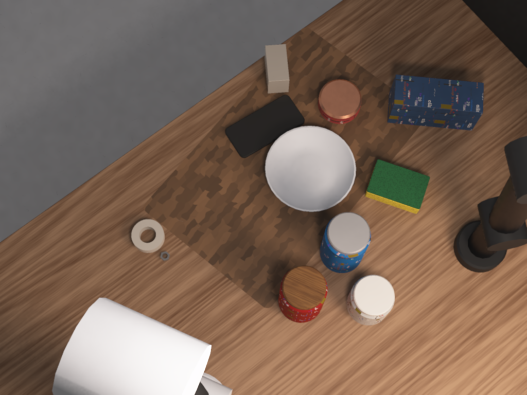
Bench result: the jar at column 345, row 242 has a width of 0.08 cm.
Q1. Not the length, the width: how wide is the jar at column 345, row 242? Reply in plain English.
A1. It looks closer to 0.08m, so I'd double-check that 0.08 cm.

